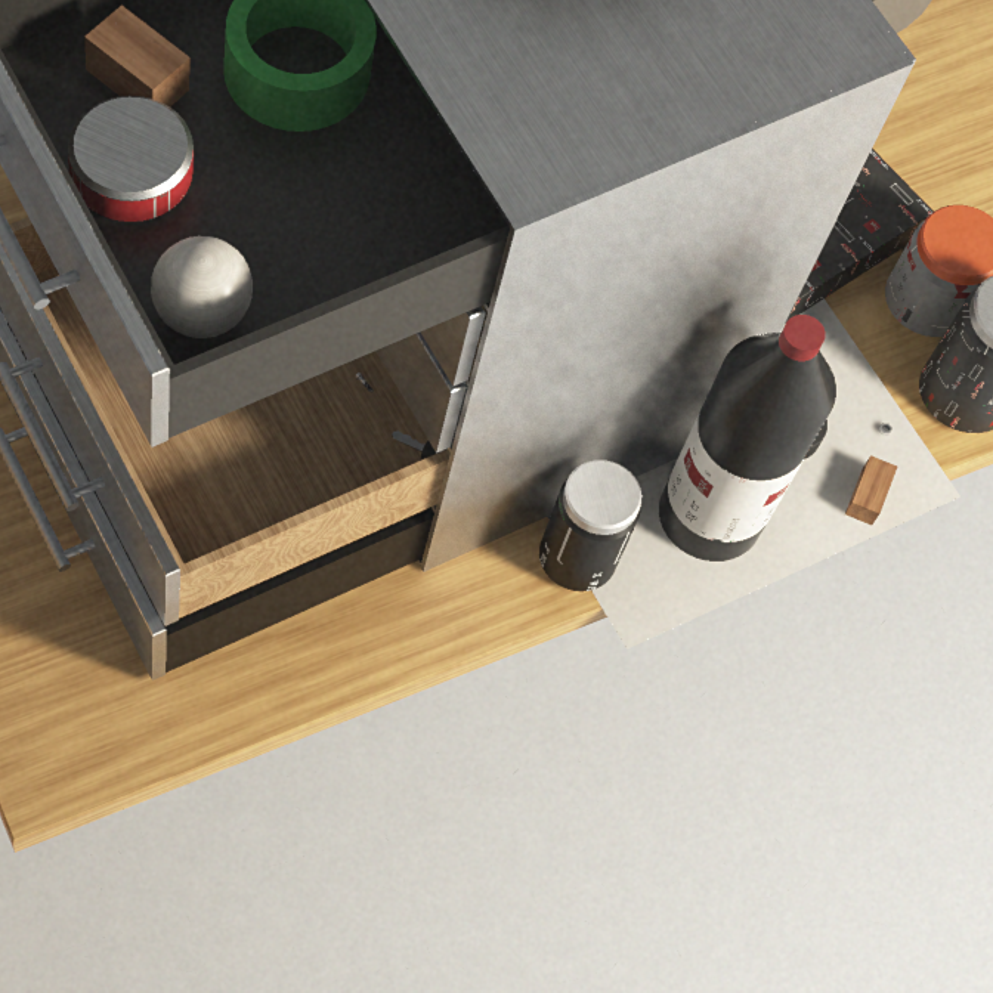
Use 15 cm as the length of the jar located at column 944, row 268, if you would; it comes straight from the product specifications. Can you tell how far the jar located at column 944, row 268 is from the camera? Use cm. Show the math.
Actual size = 15.0 cm (your figure)
Opposite edges: (896, 318), (989, 216)
Size in pixels = sqrt((989 - 896)^2 + (318 - 216)^2) = 138 px
Focal length: about 2310 px
Depth = focal length * actual size / size in pixels = 2310 * 15.0 / 138 = 251.1 cm
